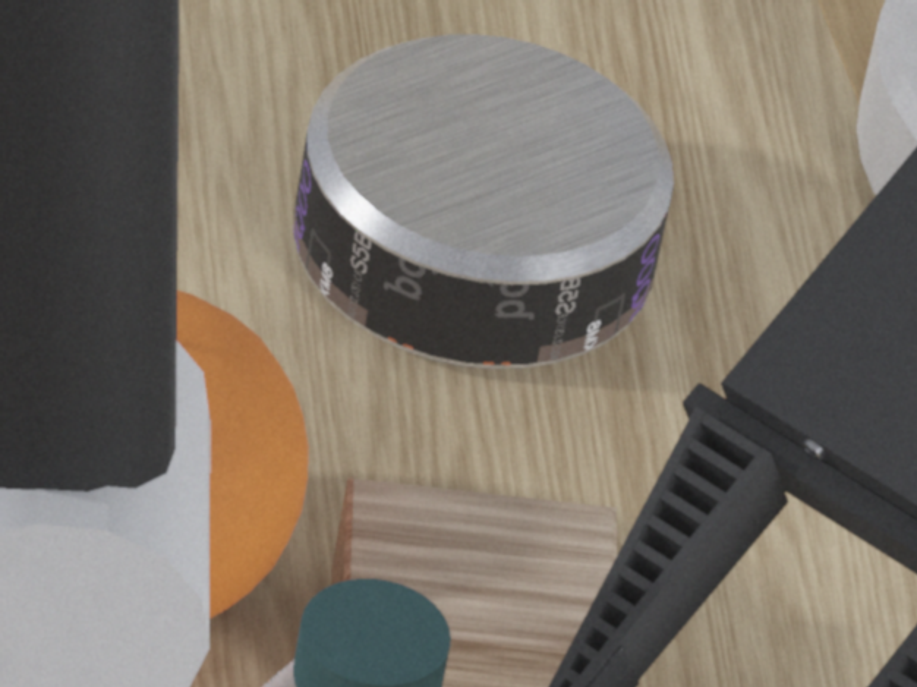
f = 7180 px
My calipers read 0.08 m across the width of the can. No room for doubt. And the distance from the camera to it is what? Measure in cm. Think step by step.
Actual size ≈ 8.0 cm, as given
Edge pixels: (301, 163), (661, 239)
Size in pixels = √((661 − 301)² + (239 − 163)²) = 368 px
Distance from the camera = focal length × actual size ÷ size in pixels = 7180 × 8.0 ÷ 368 = 156.1 cm
